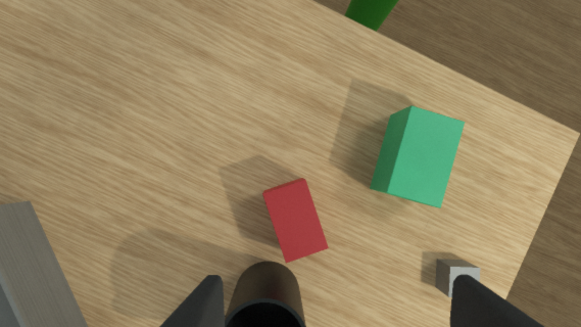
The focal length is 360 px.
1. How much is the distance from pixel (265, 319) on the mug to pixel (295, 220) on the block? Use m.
0.118
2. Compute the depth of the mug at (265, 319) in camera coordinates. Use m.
0.358
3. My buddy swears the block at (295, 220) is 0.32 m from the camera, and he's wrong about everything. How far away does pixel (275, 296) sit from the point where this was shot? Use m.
0.265
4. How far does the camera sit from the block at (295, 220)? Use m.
0.315
